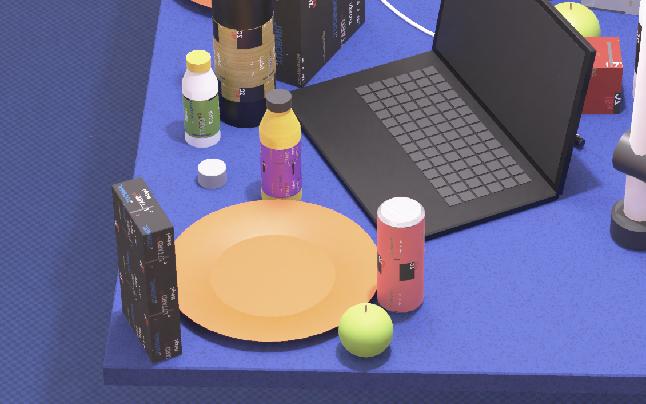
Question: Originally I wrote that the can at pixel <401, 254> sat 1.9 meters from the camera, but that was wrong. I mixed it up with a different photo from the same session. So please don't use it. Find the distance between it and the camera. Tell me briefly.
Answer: Roughly 2.71 meters.

